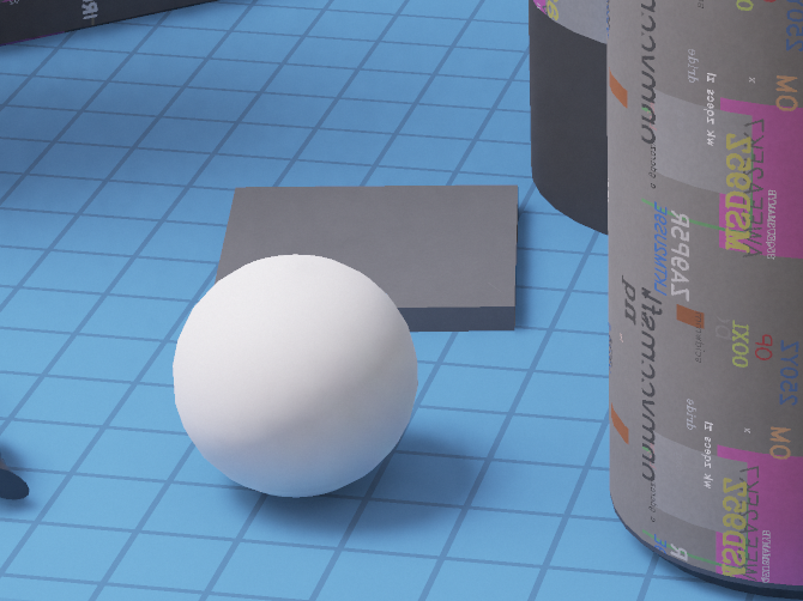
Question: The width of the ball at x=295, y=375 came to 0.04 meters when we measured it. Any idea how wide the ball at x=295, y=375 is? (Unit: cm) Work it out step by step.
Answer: Physical size: about 4.0 cm (as stated)
Answer: 4.0 cm
